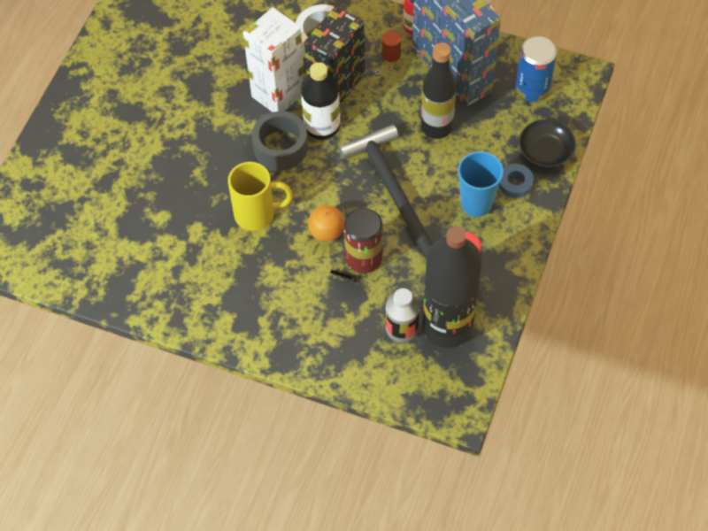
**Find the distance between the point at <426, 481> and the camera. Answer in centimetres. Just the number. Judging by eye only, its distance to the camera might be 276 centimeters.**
318

